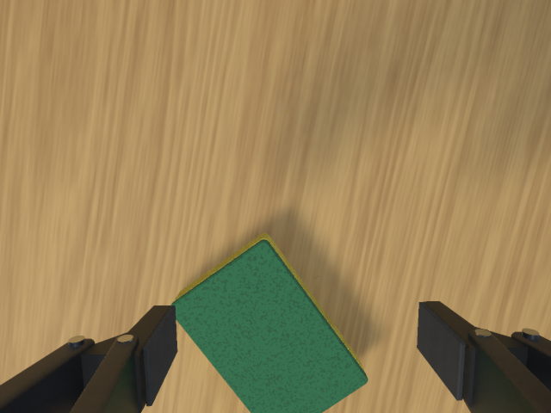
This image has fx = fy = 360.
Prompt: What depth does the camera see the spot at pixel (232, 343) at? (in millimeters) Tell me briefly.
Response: The z-distance from the camera to the spot at pixel (232, 343) is 213 mm.

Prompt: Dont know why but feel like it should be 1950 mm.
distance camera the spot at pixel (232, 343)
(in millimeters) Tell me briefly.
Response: The camera sees the spot at pixel (232, 343) at a depth of 213 mm.

